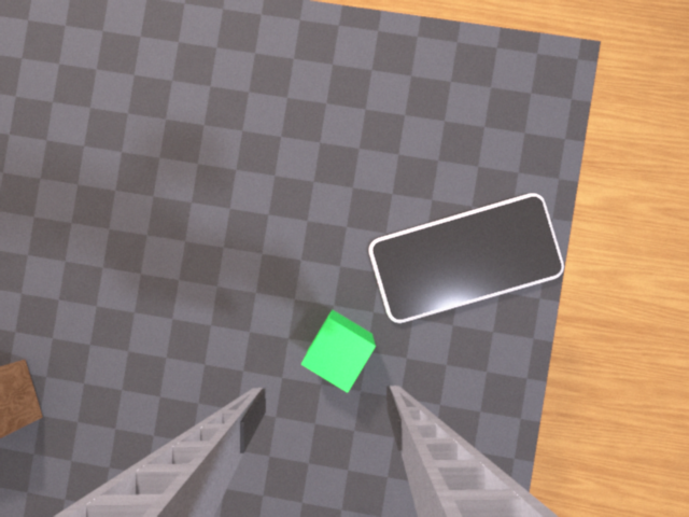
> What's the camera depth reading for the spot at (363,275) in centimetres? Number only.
26.6
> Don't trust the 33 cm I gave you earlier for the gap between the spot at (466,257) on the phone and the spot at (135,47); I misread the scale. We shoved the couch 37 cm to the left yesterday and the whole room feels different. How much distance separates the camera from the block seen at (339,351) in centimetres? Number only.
22.7
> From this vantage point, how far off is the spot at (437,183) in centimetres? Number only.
26.5
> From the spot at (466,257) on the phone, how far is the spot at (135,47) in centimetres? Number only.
33.2
